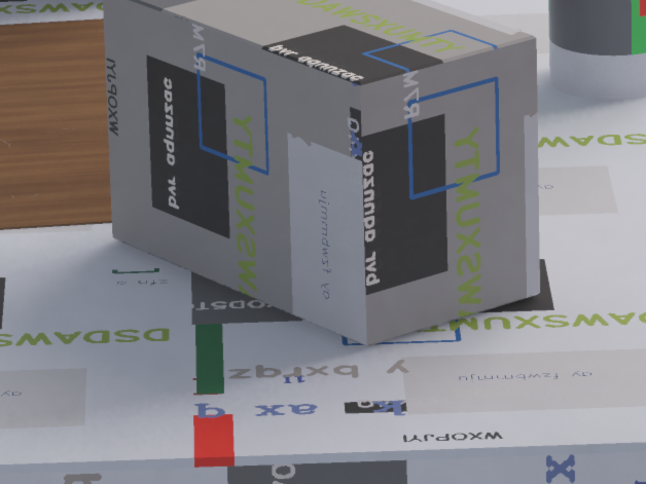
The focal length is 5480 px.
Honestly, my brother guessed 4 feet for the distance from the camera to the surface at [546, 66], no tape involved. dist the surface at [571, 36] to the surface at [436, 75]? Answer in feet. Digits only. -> 0.7
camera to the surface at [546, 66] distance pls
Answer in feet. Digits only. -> 5.9
